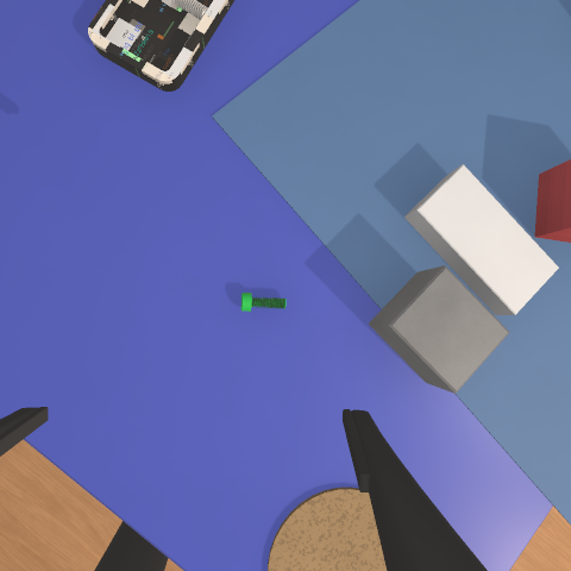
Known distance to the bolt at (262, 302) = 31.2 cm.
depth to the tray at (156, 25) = 32.3 cm
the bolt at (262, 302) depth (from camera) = 31.2 cm
